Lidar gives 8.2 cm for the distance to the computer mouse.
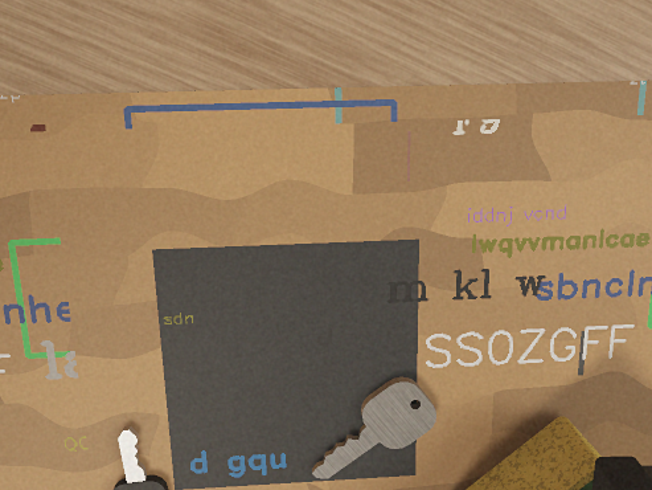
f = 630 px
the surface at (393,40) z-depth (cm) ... 20
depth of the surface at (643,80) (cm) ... 21
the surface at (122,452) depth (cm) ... 24
